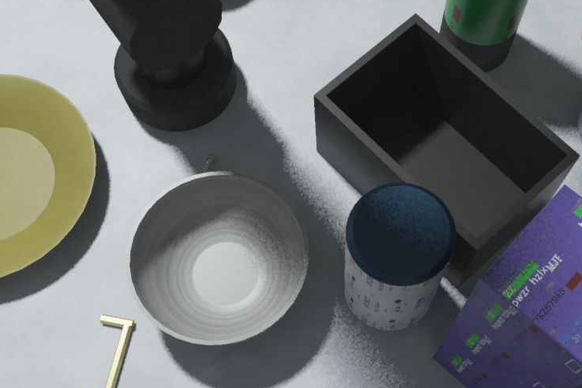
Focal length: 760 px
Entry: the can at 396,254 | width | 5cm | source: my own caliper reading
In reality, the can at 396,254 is 5cm wide.
